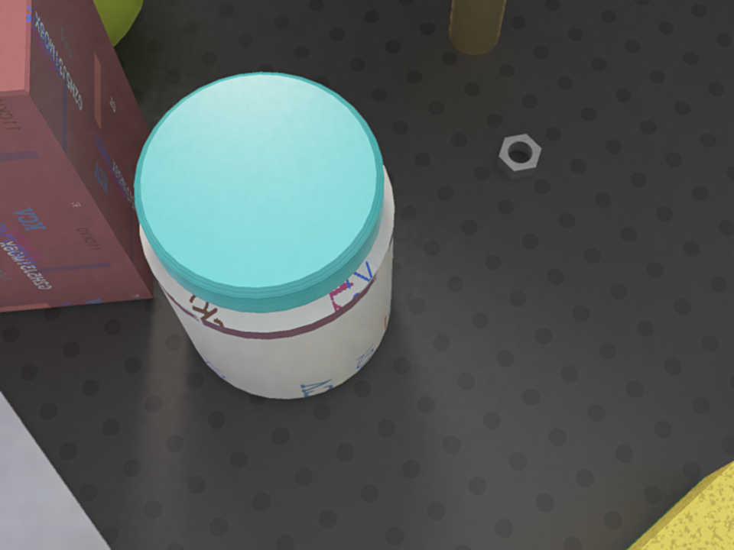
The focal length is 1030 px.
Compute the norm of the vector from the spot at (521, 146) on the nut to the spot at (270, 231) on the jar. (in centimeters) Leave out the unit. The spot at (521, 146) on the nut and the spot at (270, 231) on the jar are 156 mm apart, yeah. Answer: 15.6
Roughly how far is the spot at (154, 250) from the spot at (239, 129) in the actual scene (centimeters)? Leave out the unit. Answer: 4.2
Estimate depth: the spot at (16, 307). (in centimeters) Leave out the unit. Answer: 37.7
